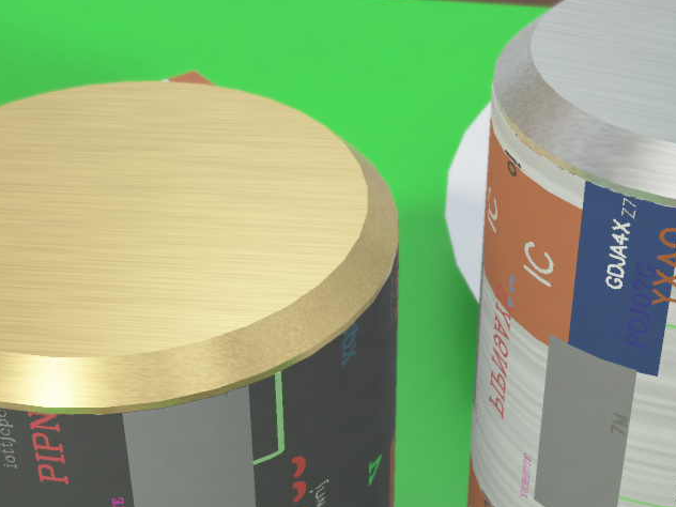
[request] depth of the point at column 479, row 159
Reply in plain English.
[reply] Somewhere near 368 mm.
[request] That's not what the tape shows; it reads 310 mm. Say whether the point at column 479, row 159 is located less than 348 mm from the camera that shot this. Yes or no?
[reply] yes
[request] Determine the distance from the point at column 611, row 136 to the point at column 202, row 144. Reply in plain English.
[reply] I get 55 mm.
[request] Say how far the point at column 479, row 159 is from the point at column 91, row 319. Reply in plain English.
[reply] It comes to 179 mm.
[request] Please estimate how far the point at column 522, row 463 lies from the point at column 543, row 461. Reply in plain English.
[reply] Straight line: 4 mm.
